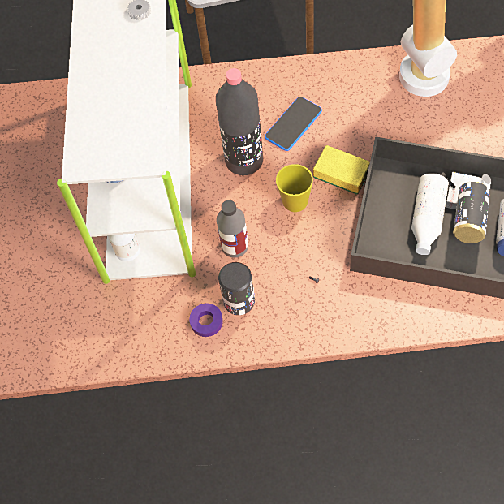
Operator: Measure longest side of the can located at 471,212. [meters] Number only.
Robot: 0.13
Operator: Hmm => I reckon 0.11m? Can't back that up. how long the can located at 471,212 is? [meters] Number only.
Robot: 0.13
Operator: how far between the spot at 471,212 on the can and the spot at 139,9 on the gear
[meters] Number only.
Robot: 0.79
